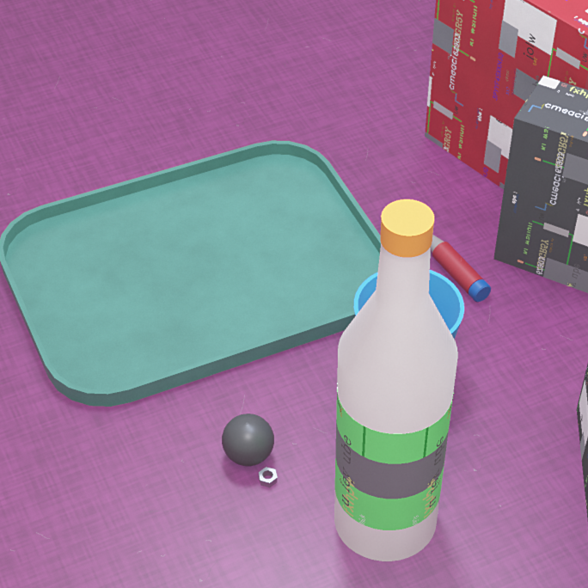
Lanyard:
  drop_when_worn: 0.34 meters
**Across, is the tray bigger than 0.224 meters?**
Yes.

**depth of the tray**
About 1.149 meters.

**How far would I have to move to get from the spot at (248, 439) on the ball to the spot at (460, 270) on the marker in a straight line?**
About 0.261 meters.

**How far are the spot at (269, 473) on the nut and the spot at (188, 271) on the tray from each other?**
About 0.227 meters.

